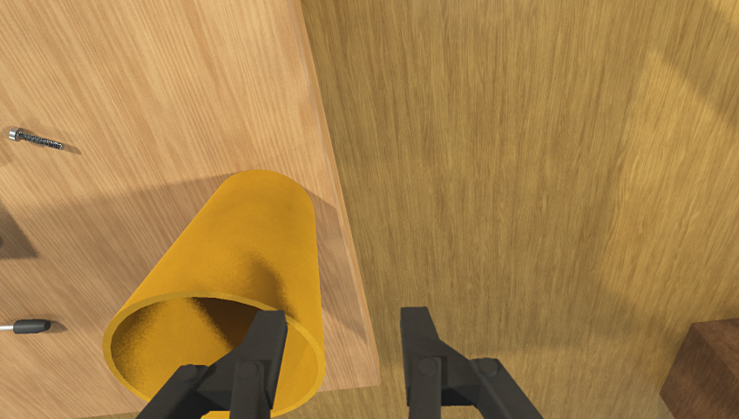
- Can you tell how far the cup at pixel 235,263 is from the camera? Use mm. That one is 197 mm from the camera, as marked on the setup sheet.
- Depth: 197 mm.
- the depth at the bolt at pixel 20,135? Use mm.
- It's 266 mm away.
